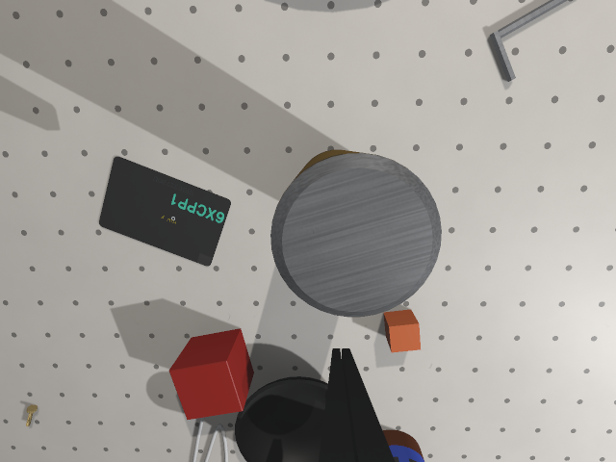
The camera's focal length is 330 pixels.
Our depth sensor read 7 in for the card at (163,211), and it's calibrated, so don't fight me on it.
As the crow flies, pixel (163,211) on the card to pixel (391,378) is 6.5 in.
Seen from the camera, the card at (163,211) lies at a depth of 7 in.
